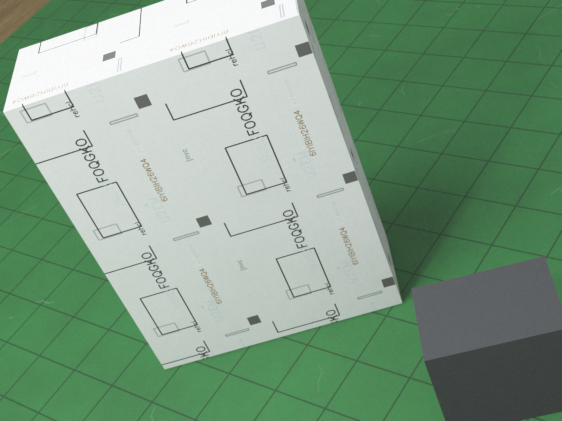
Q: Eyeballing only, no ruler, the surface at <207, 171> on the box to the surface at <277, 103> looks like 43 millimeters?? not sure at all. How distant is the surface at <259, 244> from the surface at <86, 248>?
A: About 225 millimeters.
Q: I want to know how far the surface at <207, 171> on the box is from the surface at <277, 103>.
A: Roughly 56 millimeters.
